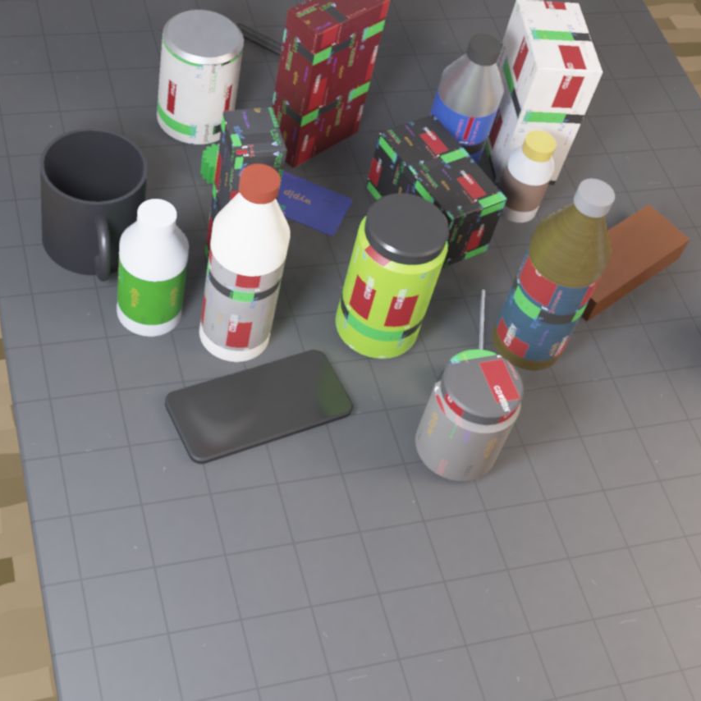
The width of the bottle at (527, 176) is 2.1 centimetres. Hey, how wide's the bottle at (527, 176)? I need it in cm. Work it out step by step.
Real span ≈ 2.1 cm (as stated)
So the width is 2.1 cm.
